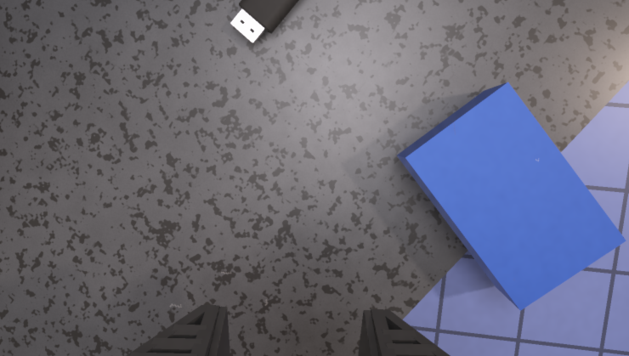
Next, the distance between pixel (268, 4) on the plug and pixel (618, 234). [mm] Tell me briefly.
Roughly 179 mm in a straight line.
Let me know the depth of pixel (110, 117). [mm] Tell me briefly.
226 mm, roughly.
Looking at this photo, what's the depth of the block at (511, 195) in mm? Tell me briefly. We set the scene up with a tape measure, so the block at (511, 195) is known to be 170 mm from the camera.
That's 170 mm.
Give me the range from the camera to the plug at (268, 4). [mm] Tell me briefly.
That's 188 mm.
